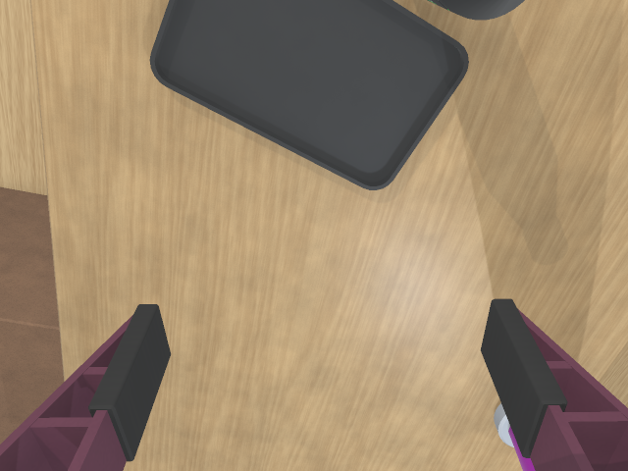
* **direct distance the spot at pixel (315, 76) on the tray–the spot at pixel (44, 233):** 120.9 centimeters
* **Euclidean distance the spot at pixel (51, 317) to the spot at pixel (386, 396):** 83.8 centimeters
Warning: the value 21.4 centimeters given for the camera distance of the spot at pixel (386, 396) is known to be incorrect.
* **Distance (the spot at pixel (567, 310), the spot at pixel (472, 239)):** 14.1 centimeters
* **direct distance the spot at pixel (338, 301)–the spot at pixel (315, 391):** 13.6 centimeters
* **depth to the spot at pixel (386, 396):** 56.7 centimeters
